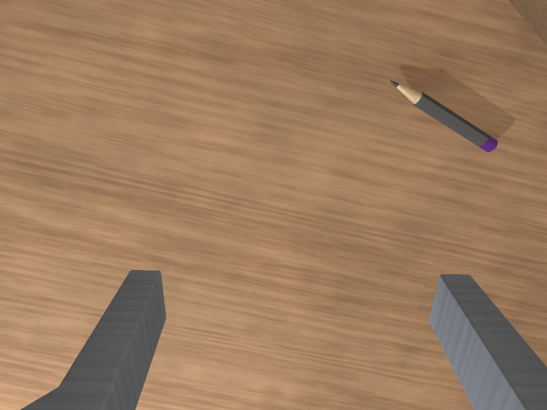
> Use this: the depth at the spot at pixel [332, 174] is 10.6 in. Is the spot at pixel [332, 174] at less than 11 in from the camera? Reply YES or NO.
YES
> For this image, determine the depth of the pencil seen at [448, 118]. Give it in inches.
9.7 in
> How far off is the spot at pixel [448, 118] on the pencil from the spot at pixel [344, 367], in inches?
8.1 in
